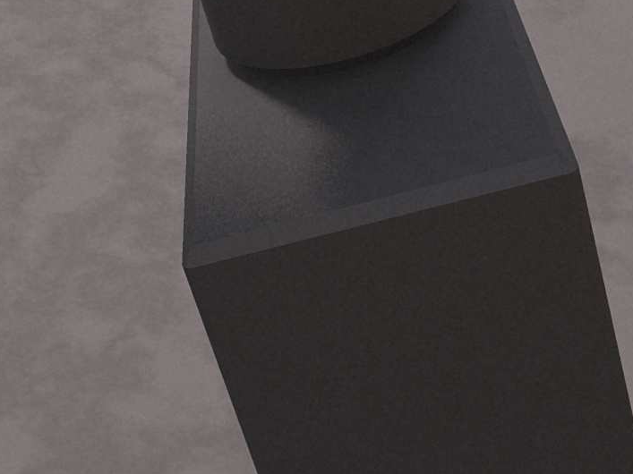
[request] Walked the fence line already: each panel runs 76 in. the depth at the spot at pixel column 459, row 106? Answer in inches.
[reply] 8.9 in
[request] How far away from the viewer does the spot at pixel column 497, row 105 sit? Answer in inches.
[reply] 8.8 in
